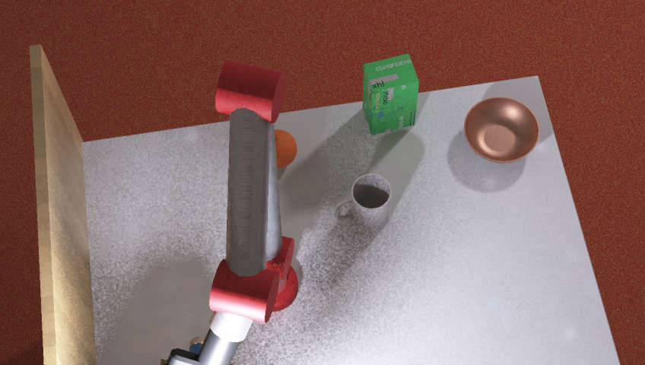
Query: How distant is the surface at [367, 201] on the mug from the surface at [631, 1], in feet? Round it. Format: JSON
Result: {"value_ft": 5}
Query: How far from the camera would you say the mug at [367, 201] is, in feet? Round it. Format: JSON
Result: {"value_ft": 7}
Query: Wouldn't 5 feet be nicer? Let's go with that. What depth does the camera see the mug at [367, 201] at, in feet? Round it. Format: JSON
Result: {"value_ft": 7}
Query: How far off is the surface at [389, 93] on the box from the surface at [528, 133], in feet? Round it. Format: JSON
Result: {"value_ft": 1}
